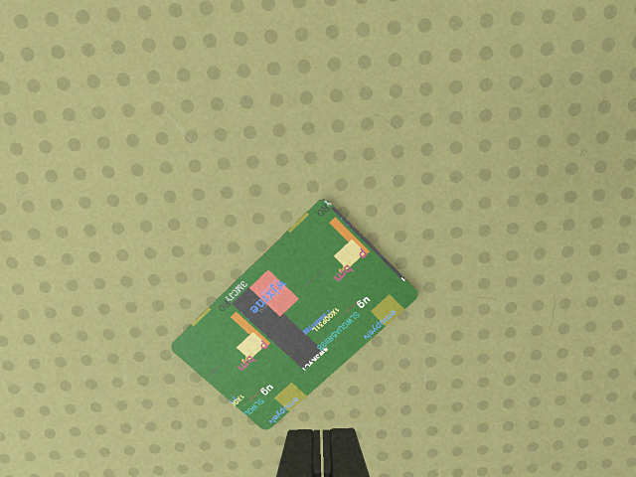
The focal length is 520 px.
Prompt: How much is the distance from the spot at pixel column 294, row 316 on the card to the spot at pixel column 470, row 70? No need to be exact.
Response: 0.11 metres

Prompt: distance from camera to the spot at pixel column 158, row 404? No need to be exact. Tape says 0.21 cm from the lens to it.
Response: About 0.21 metres, going by the photo. Is 0.21 cm a typo?

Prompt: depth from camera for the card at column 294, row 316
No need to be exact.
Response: 0.2 metres

